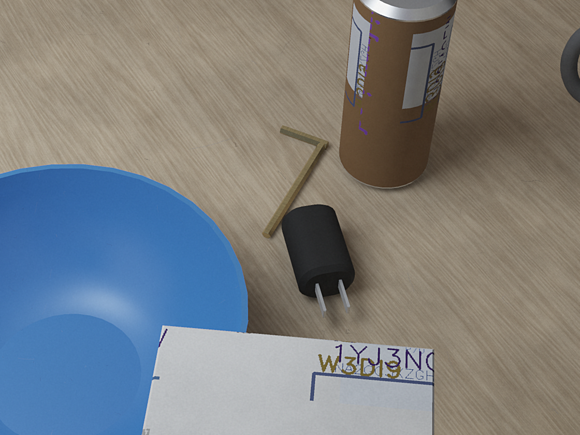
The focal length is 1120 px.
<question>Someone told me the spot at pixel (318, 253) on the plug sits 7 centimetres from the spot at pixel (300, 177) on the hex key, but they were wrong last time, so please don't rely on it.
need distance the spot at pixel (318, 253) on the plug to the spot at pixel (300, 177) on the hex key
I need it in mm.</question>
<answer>Roughly 77 mm</answer>
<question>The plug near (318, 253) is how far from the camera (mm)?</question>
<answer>Roughly 588 mm</answer>
